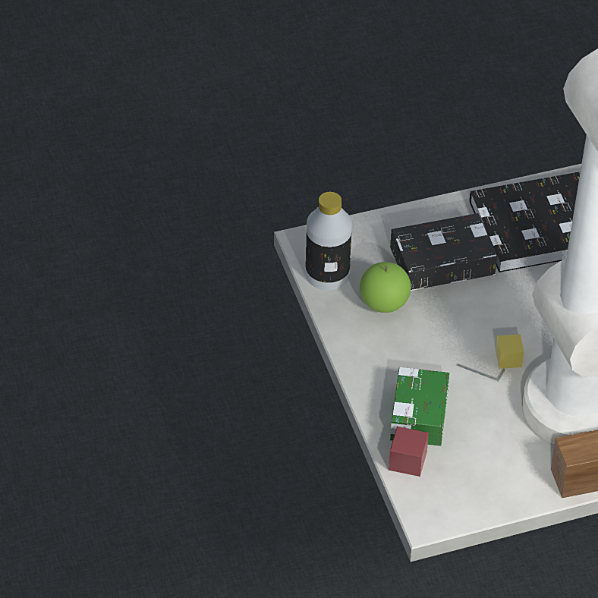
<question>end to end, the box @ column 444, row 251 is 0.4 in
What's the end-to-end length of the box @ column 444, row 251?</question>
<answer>It looks closer to 0.4 feet, so I'd double-check that 0.4 in.</answer>
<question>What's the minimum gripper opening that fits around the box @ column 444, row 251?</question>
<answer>Approximately 0.3 feet.</answer>
